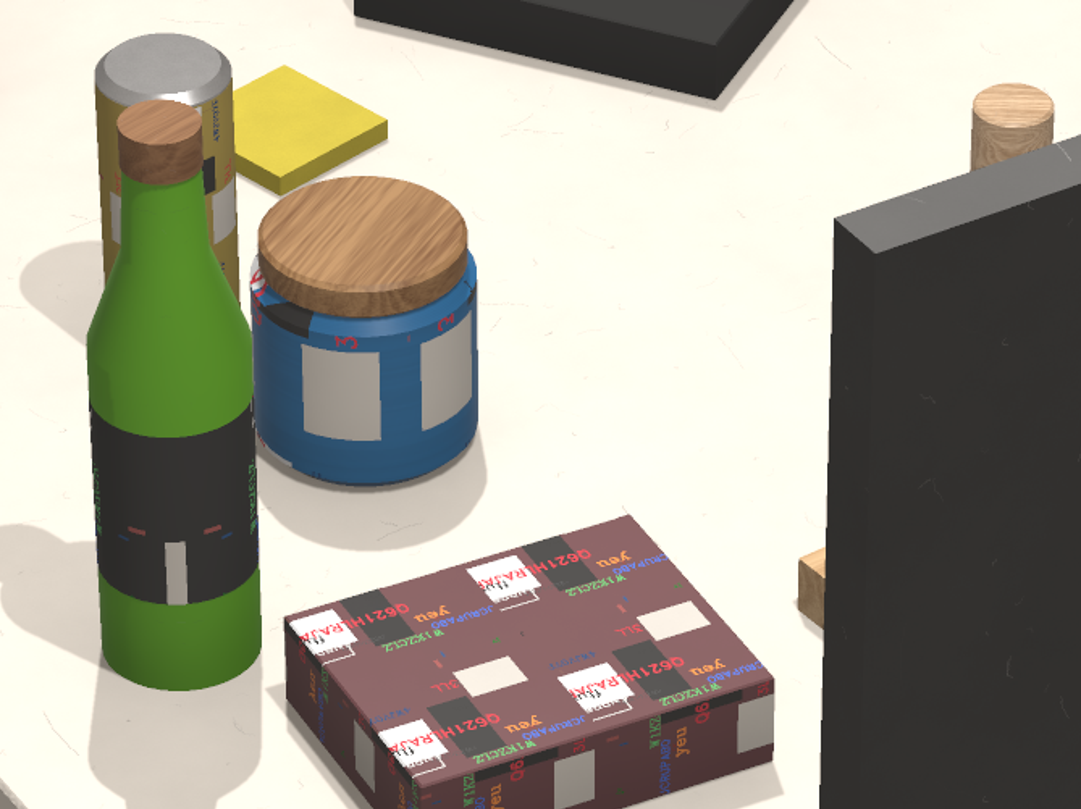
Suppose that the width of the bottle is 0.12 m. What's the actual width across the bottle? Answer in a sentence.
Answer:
The answer is 0.12 m.
